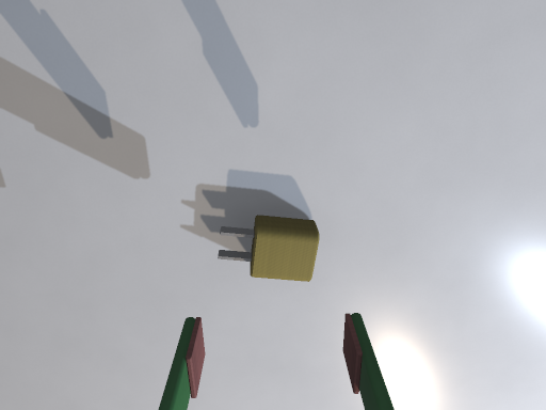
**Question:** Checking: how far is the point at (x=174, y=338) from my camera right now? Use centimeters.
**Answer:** Its depth is about 21.5 centimetres.

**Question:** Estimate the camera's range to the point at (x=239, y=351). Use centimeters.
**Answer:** Close to 22 centimetres.

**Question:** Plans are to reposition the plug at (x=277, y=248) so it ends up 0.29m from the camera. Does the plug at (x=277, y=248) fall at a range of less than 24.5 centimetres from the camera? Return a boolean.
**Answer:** true

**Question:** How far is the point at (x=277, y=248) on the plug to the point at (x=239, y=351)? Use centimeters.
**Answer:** Somewhere around 8.3 centimetres.

